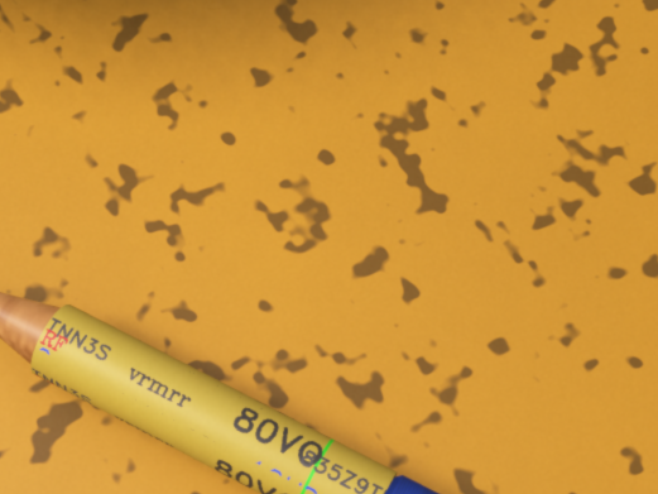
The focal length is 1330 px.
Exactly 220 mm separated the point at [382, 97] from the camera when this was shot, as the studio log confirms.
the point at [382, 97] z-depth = 220 mm.
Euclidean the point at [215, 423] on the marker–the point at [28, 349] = 29 mm.
